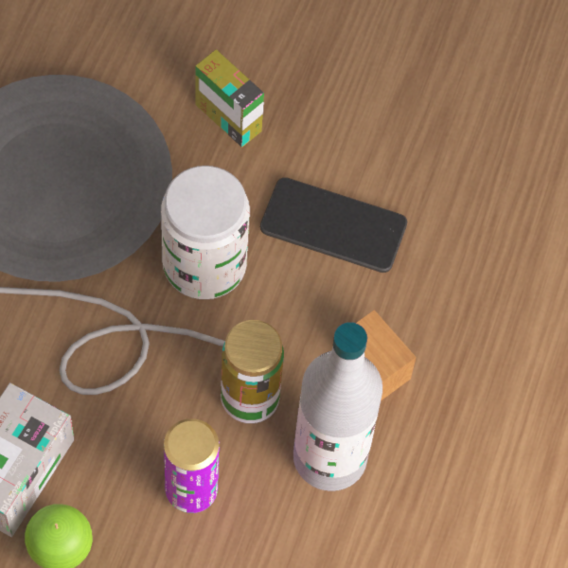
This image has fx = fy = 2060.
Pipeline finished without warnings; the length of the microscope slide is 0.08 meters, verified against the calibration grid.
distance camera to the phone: 2.22 meters
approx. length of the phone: 0.15 meters
